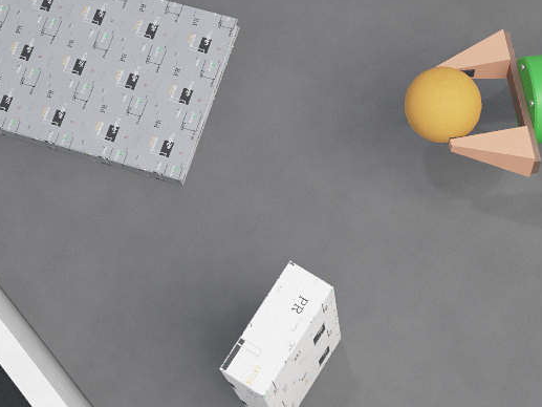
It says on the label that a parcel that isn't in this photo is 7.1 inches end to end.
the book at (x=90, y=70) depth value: 44.7 inches.
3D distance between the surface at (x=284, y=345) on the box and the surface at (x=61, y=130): 14 inches.
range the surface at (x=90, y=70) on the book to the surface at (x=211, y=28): 4.6 inches.
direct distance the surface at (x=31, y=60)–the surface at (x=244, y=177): 8.9 inches.
